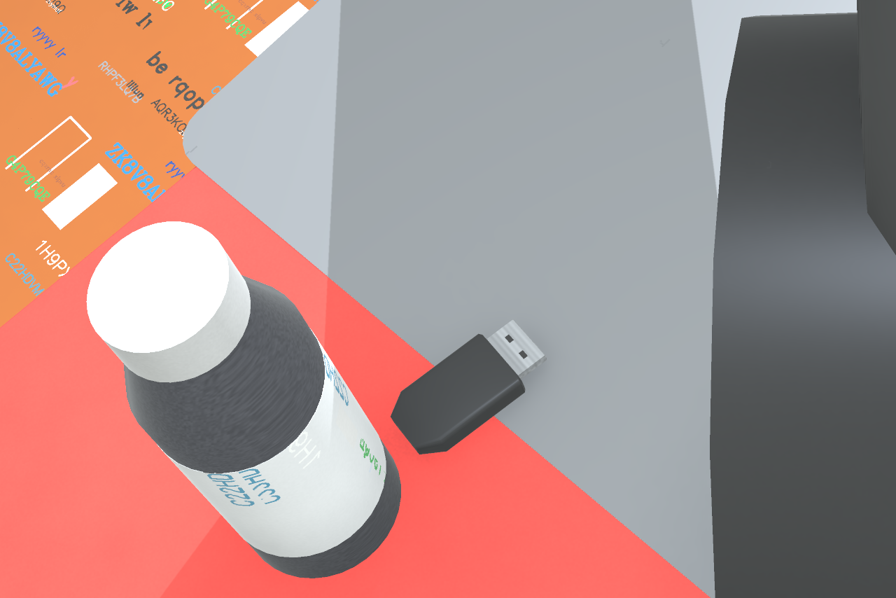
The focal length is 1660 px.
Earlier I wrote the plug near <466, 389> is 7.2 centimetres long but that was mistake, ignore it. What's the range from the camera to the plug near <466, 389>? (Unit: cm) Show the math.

Actual span ≈ 4.1 cm
Endpoints: (404, 435), (531, 340)
Span in pixels = sqrt((531 - 404)^2 + (435 - 340)^2) = 159 px
Distance from the camera = focal length * actual span / span in pixels = 1660 * 4.1 / 159 = 42.8 cm
